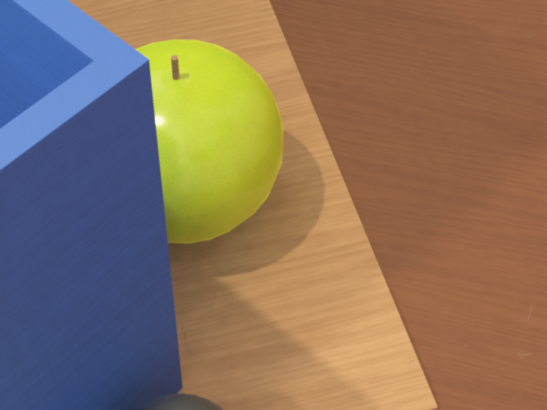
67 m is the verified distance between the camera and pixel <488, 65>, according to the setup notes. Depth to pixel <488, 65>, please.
It looks closer to 0.587 m, so I'd double-check that 67 m.
